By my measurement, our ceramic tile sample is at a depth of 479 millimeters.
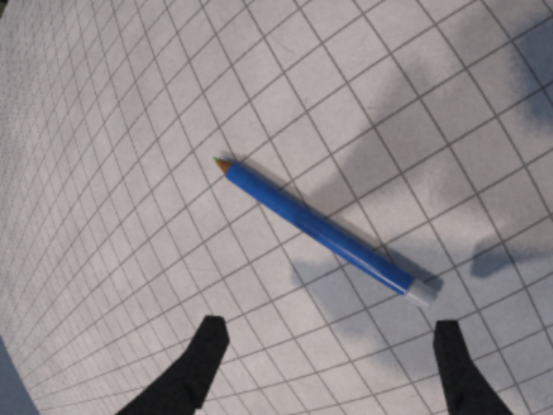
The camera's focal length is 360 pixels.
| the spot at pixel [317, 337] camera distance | 157 millimeters |
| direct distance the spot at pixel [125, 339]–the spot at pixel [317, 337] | 163 millimeters |
